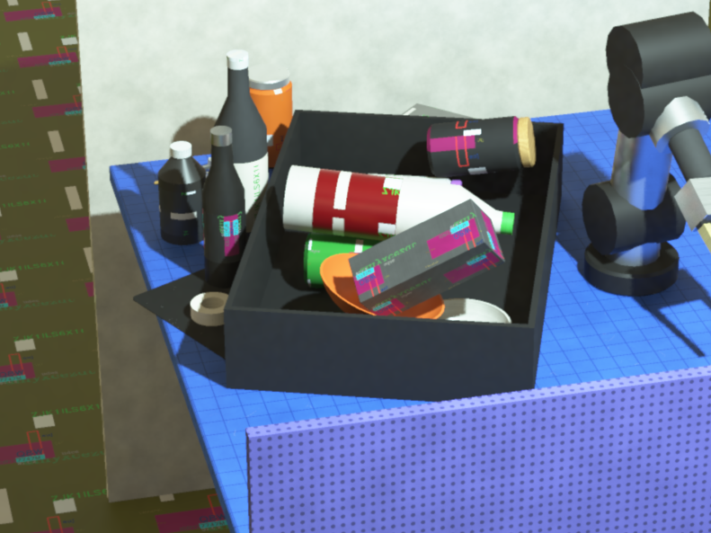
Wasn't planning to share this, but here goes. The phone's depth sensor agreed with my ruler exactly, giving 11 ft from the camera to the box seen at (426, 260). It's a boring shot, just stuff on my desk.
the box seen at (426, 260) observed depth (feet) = 11
